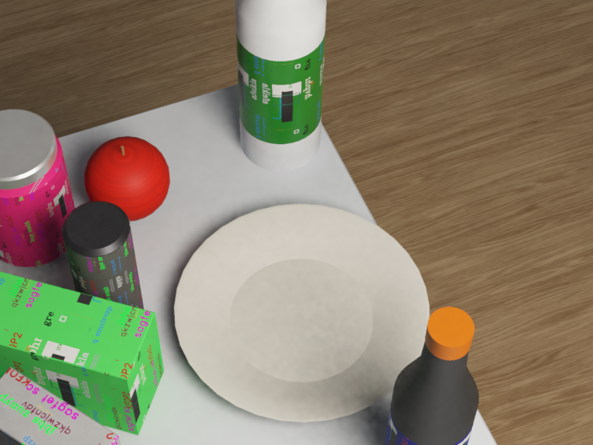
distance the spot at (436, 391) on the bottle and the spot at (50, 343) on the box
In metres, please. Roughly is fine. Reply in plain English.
0.3 metres

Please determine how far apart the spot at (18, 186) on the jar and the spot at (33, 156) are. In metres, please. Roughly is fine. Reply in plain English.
Close to 0.03 metres.

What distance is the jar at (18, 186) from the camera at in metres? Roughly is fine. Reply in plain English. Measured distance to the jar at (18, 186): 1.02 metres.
You said it's 1.02 metres.

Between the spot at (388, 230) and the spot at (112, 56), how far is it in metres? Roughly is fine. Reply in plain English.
I get 0.6 metres.

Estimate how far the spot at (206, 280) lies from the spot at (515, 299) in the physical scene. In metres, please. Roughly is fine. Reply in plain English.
0.94 metres

